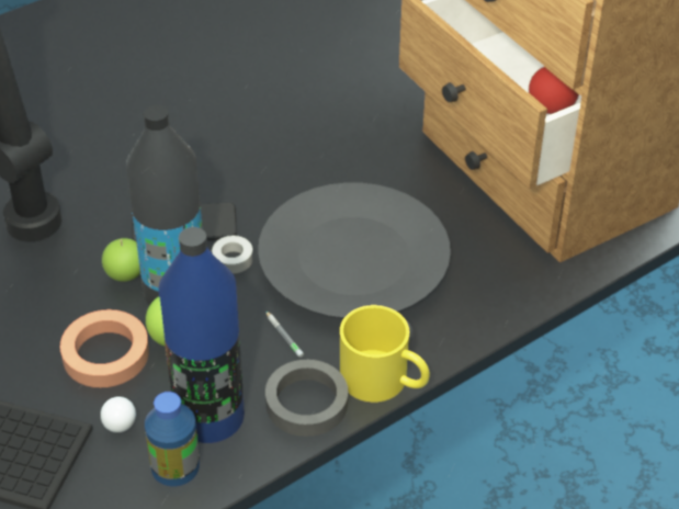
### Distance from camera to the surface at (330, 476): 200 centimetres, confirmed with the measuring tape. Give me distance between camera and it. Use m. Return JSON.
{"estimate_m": 2}

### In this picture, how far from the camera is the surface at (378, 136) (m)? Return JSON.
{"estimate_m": 1.63}

